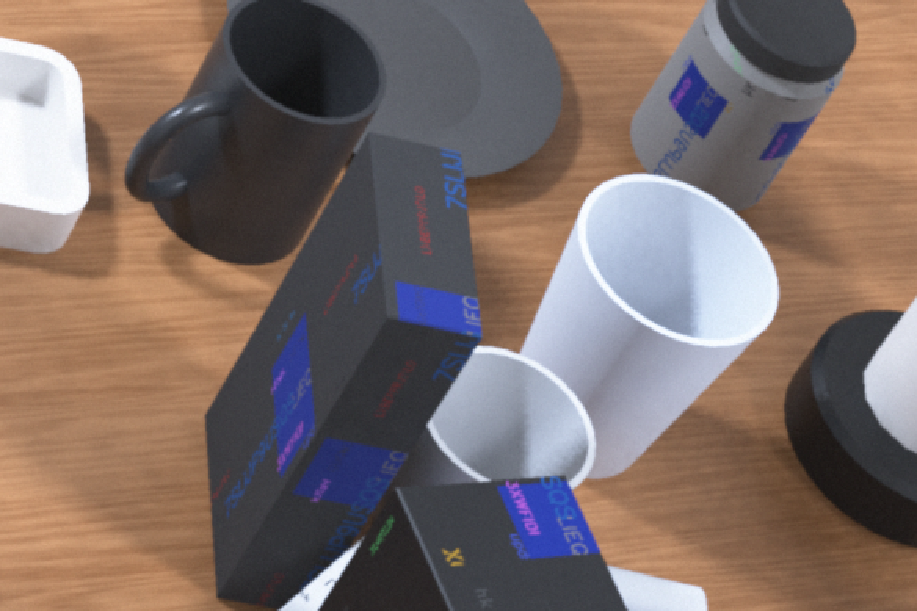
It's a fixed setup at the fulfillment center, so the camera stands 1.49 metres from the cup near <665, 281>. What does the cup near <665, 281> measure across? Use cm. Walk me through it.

Distance from the camera ≈ 149.0 cm (given)
Endpoints: (560, 380), (728, 209)
Size in the image = √((728 − 560)² + (380 − 209)²) = 240 px
Focal length ≈ 4490 px
Real size = distance from the camera × size in the image / focal length = 149.0 × 240 / 4490 = 8.0 cm
